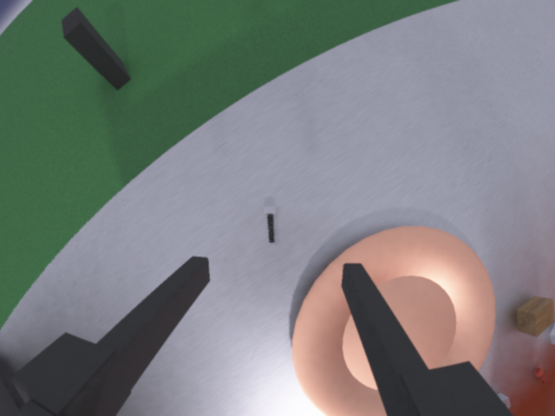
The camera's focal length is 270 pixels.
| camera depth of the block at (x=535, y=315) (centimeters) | 16.6 |
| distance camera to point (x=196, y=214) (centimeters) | 23 |
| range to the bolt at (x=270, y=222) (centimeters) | 21.9 |
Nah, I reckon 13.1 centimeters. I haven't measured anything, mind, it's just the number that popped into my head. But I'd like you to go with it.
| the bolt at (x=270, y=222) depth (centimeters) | 21.9 |
